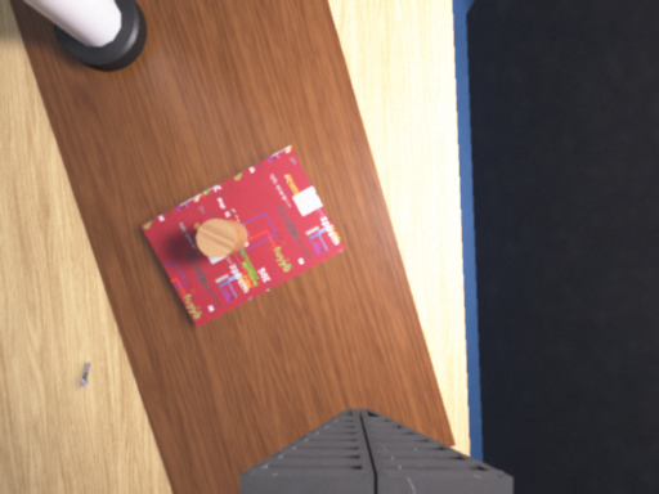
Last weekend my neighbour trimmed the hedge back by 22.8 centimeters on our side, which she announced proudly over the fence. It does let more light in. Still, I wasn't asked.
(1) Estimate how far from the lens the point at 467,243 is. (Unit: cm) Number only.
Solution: 101
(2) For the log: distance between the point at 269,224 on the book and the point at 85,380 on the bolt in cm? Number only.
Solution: 27.7
